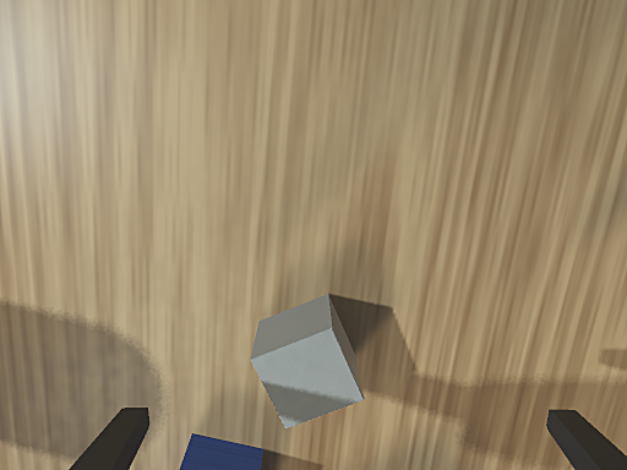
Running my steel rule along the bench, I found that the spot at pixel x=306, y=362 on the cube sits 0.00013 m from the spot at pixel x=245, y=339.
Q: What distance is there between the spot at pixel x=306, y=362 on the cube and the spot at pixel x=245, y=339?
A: 0.00013 m can't be right. It looks like about 0.036 m.
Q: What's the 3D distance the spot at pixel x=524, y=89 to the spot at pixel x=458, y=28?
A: 0.029 m
